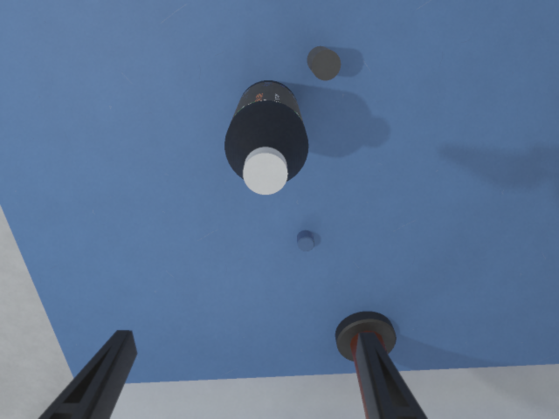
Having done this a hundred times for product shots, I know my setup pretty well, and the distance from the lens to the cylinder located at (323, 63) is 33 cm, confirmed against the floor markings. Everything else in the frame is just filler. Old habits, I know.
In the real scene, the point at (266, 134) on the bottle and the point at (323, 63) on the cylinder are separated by 11.9 cm, point to point.
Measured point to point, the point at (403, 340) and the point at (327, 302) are 13.6 cm apart.
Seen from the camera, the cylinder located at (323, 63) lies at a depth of 33 cm.
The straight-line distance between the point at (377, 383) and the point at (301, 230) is 37.7 cm.
